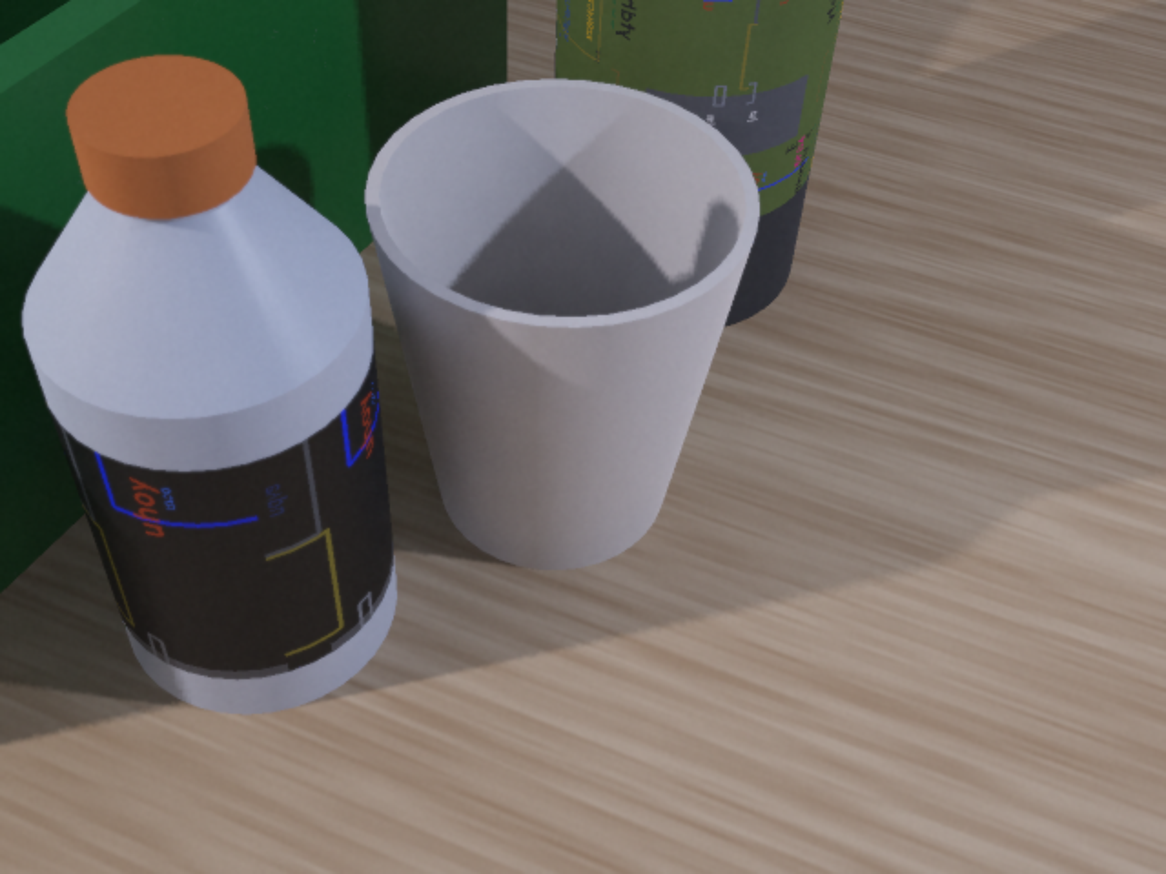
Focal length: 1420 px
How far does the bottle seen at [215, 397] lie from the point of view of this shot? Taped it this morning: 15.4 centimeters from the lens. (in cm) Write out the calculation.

Distance = 15.4 cm (your figure)
No estimate is needed, so the answer is 15.4 cm.
